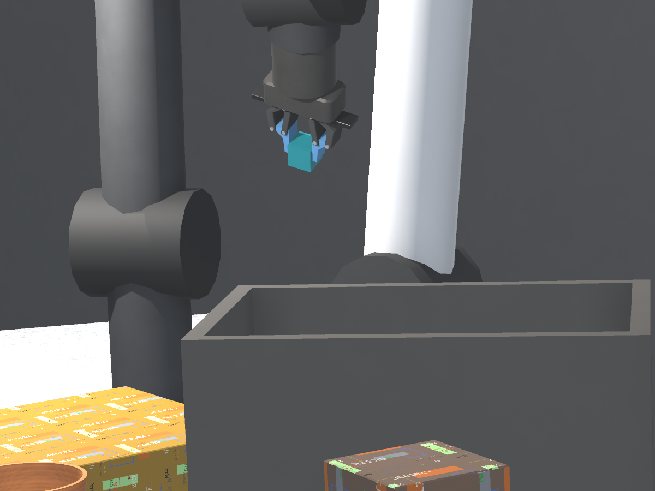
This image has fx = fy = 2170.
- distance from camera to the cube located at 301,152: 7.8ft
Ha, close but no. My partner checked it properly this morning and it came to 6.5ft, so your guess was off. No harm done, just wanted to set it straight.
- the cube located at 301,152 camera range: 6.5ft
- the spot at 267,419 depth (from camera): 3.8ft
